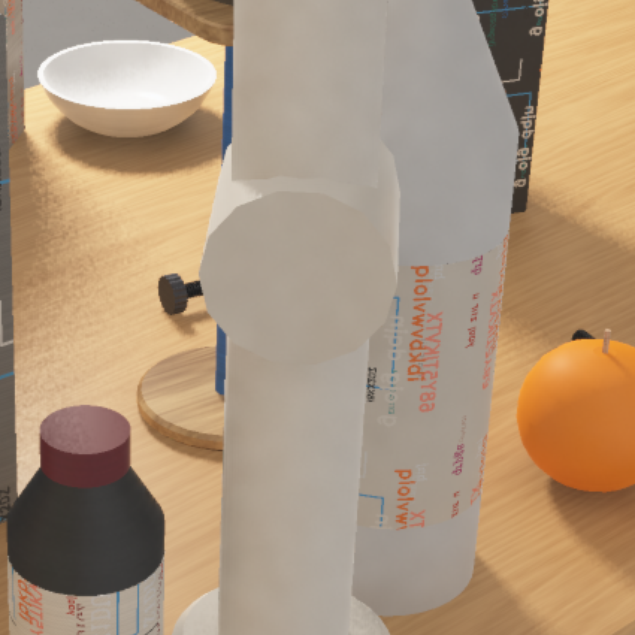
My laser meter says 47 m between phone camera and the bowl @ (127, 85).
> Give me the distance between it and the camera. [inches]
About 47.4 inches, going by the photo. Is 47 m a typo?
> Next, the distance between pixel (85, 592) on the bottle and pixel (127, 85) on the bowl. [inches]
22.8 inches
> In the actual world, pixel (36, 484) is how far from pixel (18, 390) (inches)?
9.6 inches
